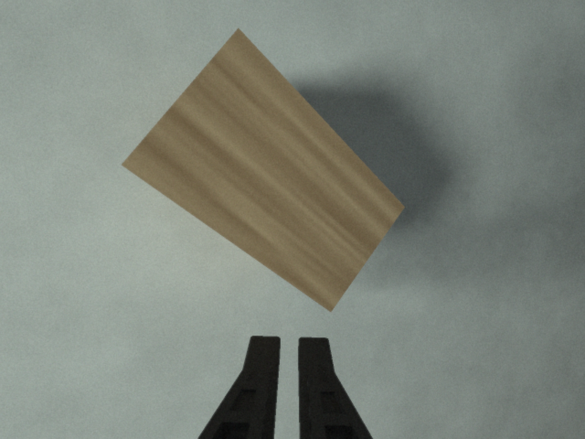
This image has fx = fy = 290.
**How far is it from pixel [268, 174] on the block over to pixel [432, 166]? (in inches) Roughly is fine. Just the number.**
5

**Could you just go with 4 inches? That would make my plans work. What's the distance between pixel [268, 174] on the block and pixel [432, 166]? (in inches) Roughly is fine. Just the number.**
5

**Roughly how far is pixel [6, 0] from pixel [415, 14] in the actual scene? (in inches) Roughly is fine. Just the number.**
7

